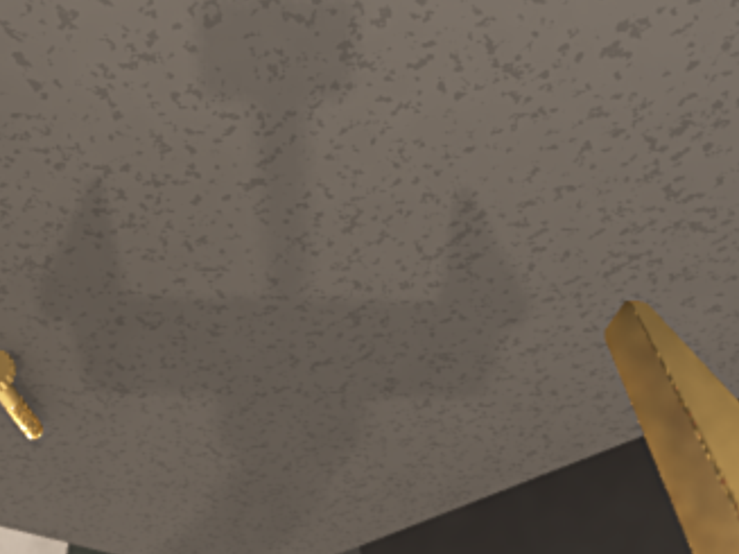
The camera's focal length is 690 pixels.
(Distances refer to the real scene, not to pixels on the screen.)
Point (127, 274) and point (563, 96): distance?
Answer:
16 cm
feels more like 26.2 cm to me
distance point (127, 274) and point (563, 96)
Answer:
16 cm
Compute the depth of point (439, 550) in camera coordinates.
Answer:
62.3 cm
